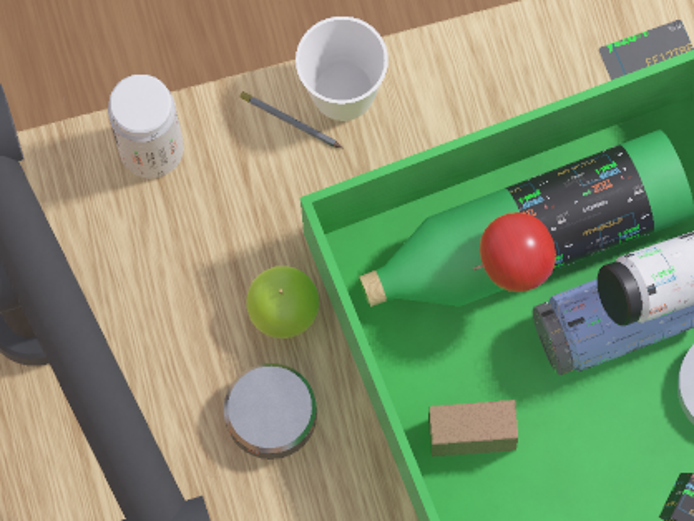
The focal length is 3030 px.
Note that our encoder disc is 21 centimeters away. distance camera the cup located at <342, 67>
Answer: 290 centimeters.
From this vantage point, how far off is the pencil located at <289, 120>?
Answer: 288 centimeters.
